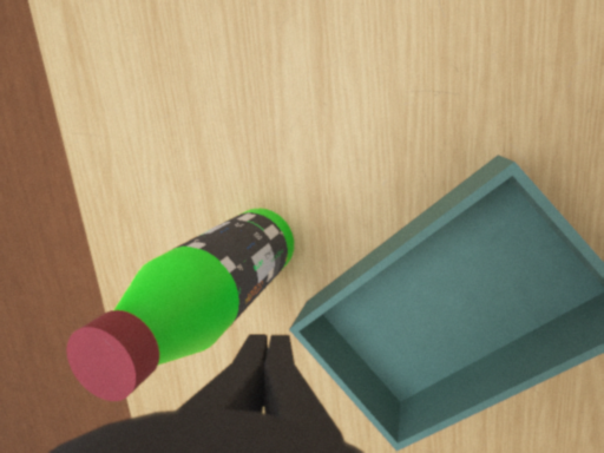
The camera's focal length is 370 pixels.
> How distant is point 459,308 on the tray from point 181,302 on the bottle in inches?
Approx. 6.9 in
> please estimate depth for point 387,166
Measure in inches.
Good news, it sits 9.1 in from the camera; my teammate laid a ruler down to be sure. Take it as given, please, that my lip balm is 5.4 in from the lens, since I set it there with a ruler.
9.1 in
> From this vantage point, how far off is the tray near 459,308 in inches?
Approx. 9.4 in
